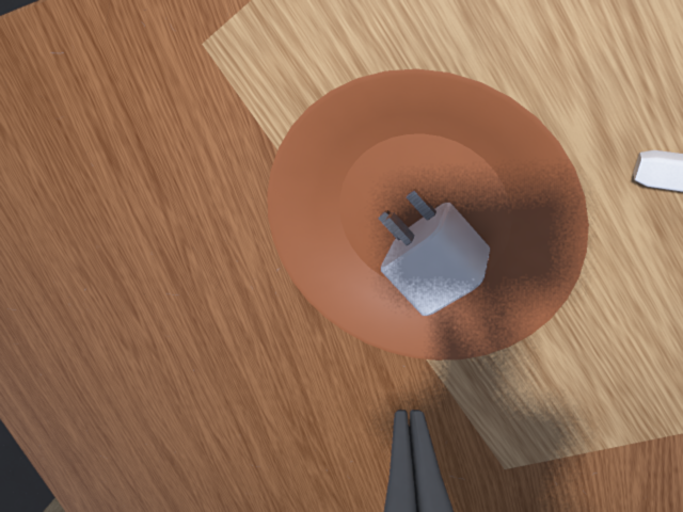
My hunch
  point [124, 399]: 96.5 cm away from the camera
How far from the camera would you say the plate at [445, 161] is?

Looks like 32 cm.

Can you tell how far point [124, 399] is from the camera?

Depth: 53.9 cm.

